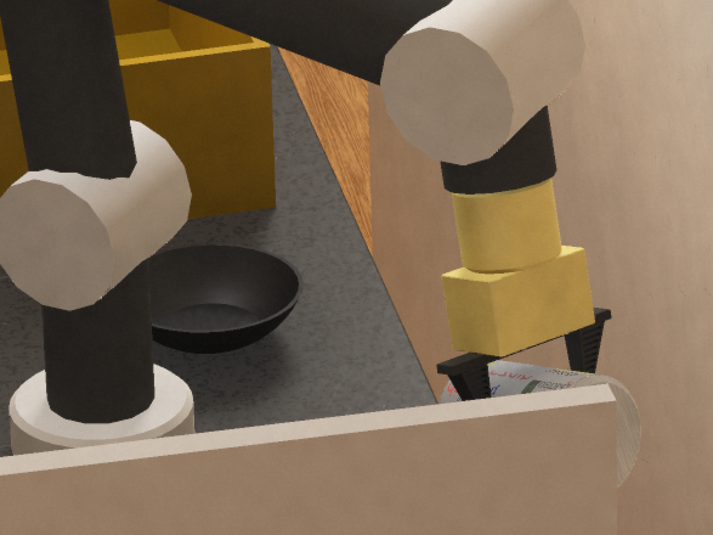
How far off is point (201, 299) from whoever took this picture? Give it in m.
3.94
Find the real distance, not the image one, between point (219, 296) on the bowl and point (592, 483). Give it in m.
0.64
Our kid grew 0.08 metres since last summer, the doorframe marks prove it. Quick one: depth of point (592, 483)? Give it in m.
3.35
